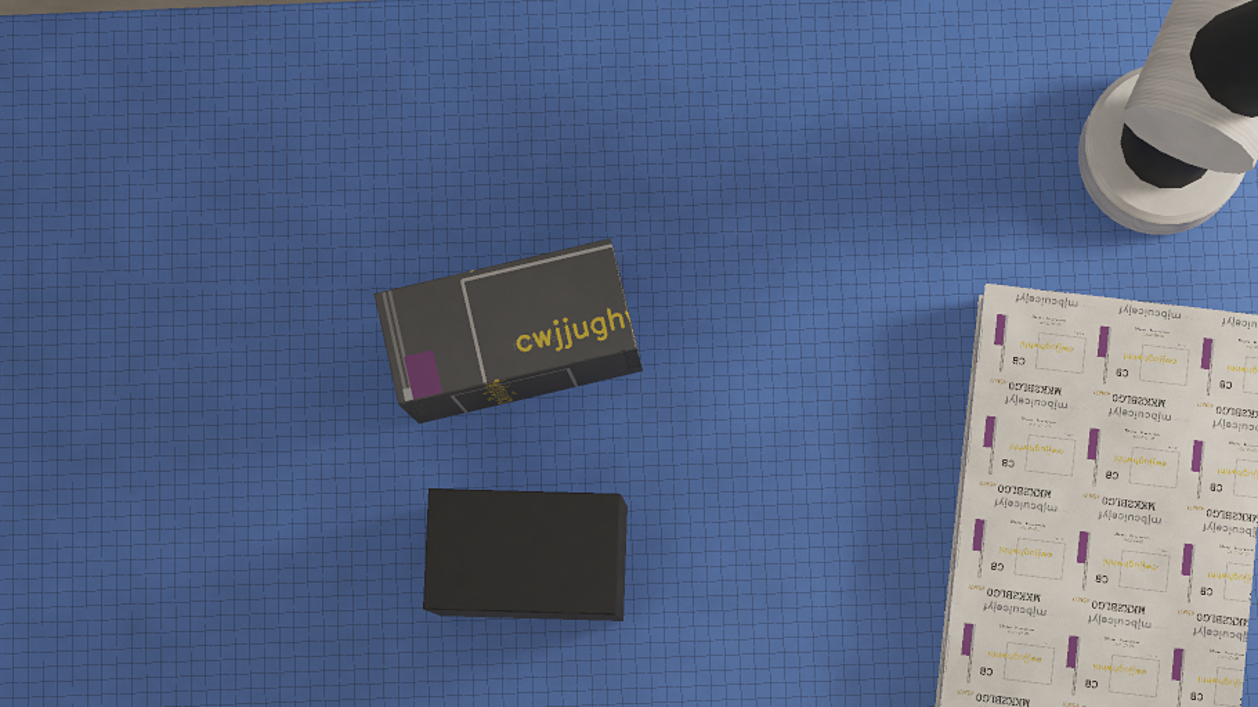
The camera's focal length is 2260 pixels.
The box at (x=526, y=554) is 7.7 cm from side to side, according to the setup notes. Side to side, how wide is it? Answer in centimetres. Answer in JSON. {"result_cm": 7.7}
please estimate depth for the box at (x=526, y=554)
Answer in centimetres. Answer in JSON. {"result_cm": 138.4}
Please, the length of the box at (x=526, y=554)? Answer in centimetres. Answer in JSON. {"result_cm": 12.2}
